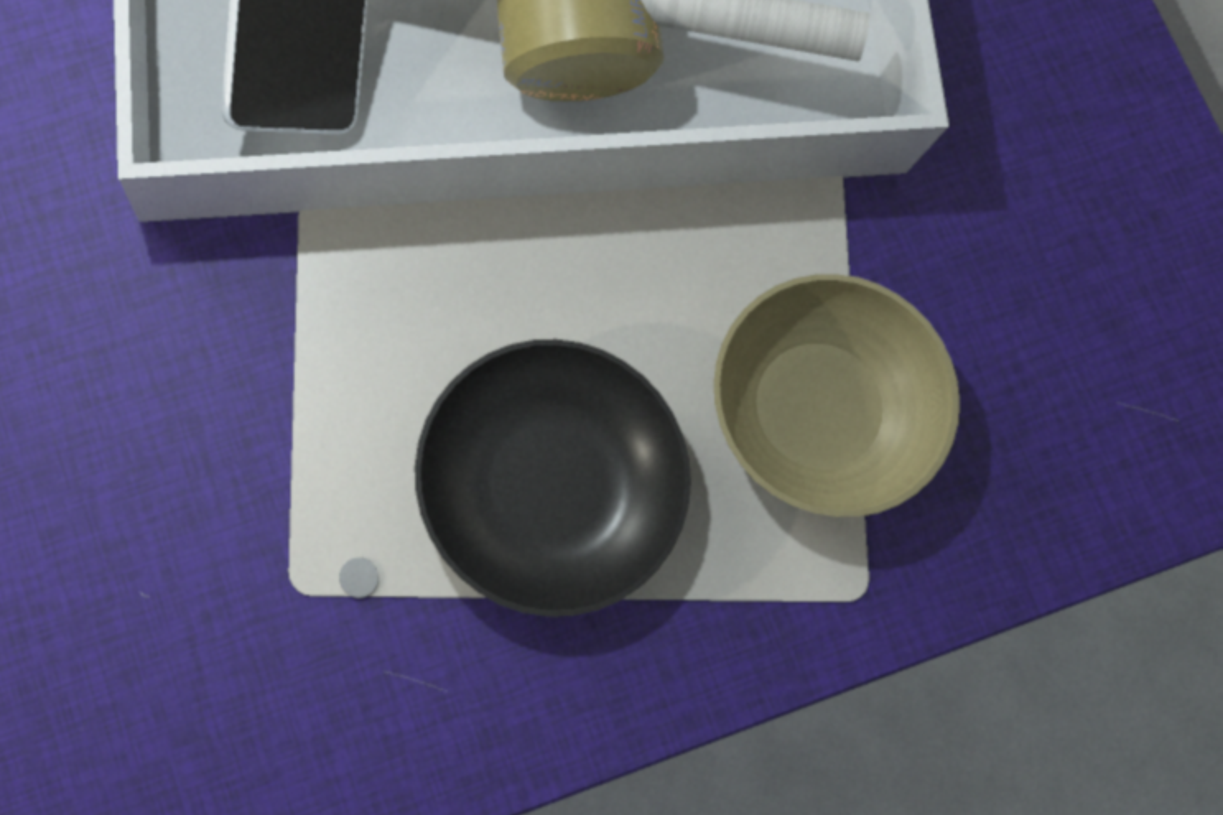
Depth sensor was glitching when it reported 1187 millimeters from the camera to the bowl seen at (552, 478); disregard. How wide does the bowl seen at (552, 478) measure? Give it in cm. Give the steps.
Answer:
Depth ≈ 87.3 cm
Edges: (415, 477), (690, 477)
Apparent span = 690 - 415 = 275 px
Focal length ≈ 1810 px
Actual span = depth · apparent span / focal length = 87.3 · 275 / 1810 = 13.3 cm
